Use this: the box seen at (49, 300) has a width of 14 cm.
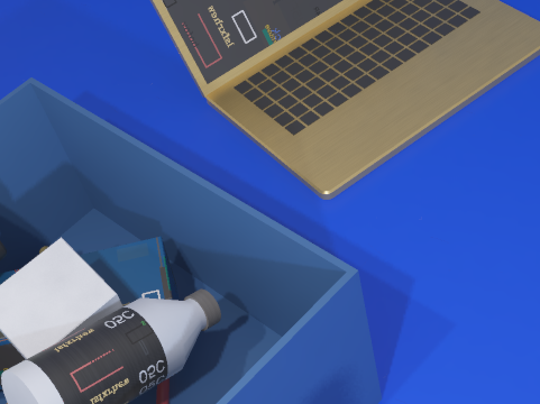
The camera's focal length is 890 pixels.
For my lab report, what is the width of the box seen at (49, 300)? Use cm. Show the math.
Physical size = 14.0 cm, as given
No estimate is needed, so the answer is 14.0 cm.
